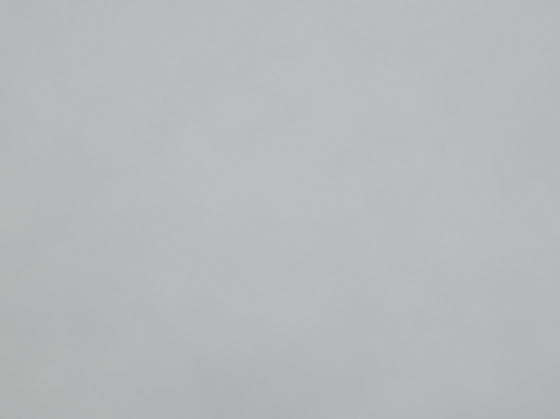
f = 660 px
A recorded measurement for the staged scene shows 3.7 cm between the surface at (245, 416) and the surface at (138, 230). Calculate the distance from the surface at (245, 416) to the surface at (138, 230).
3.7 cm
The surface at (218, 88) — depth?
around 10.5 cm
